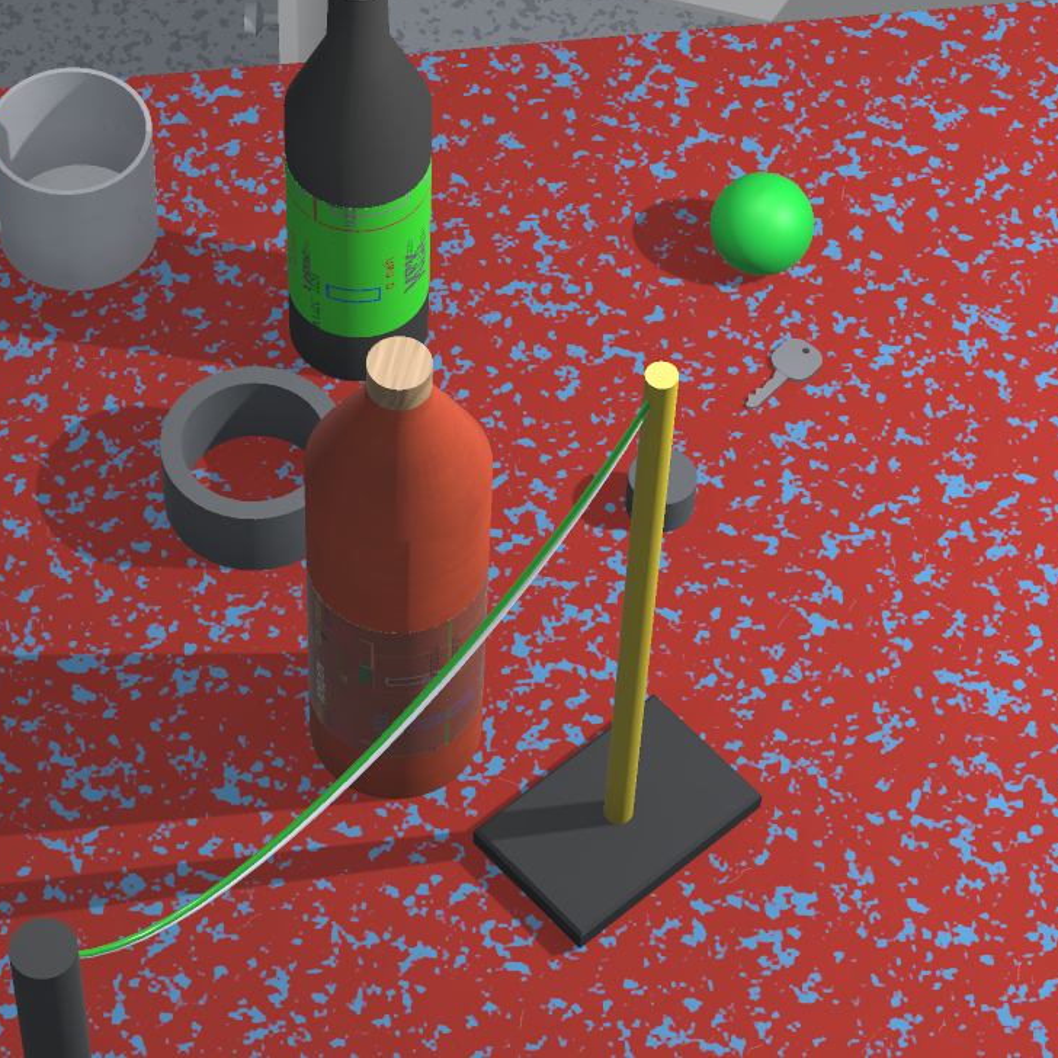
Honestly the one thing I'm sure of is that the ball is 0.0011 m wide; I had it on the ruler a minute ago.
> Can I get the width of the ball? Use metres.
0.0011 m can't be right. It looks like about 0.06 m.
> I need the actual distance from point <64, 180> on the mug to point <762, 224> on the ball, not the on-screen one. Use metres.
approx. 0.39 m
